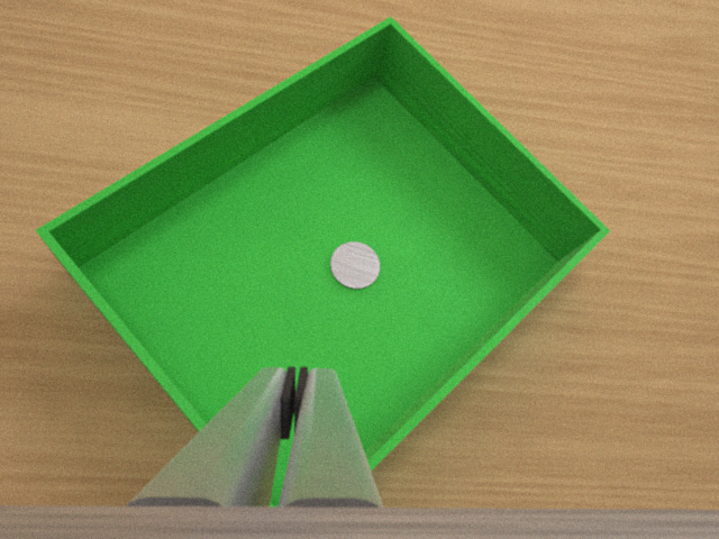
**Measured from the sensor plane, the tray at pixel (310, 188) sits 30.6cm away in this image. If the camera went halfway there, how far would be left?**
15.3cm

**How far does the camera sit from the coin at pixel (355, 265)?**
29.3cm

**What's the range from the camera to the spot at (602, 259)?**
32.8cm

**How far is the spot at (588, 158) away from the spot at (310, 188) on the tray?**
17.2cm

